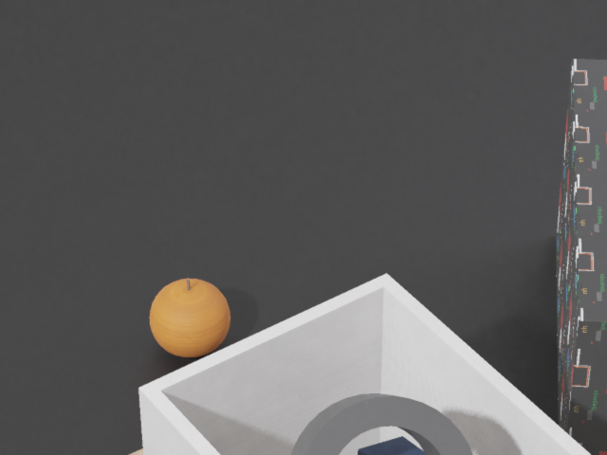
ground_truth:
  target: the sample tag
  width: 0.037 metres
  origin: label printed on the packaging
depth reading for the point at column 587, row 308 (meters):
1.42
